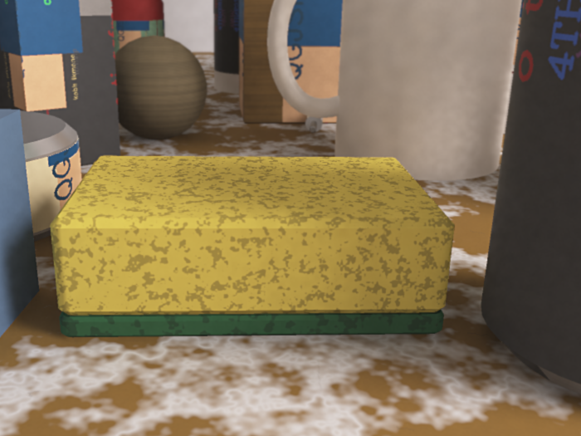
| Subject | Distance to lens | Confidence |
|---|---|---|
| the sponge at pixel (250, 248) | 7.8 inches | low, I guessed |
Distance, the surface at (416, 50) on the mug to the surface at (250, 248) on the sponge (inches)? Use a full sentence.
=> The direct distance between the surface at (416, 50) on the mug and the surface at (250, 248) on the sponge works out to 6.9 inches.
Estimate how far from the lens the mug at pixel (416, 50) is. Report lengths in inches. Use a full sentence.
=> The z-distance from the camera to the mug at pixel (416, 50) is 12.4 inches.
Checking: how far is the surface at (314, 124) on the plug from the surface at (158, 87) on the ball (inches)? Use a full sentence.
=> The Euclidean distance from the surface at (314, 124) on the plug to the surface at (158, 87) on the ball measures 3.9 inches.
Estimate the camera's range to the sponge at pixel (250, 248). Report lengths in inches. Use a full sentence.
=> The z-distance from the camera to the sponge at pixel (250, 248) is 6.9 inches.
